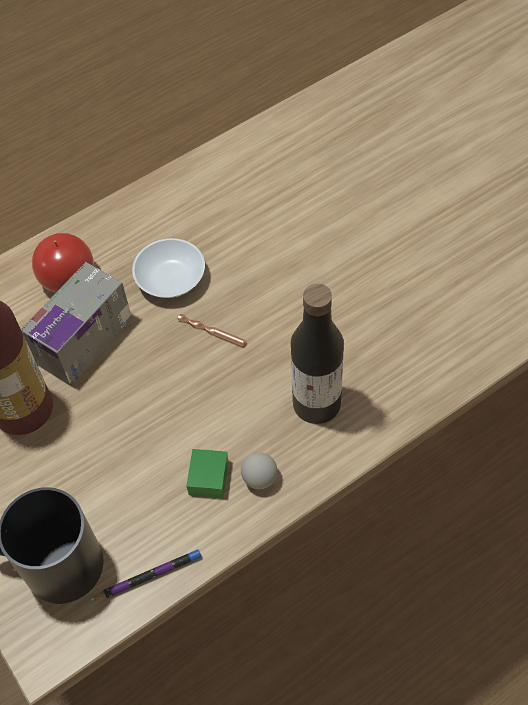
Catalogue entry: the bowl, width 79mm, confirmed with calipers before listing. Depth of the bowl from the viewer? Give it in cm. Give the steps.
Actual span = 7.9 cm (your figure)
Opposite edges: (133, 268), (204, 268)
Span in the image = 204 − 133 = 71 px
Focal length ≈ 990 px
Distance = focal length × actual span / span in the image = 990 × 7.9 / 71 = 110.2 cm
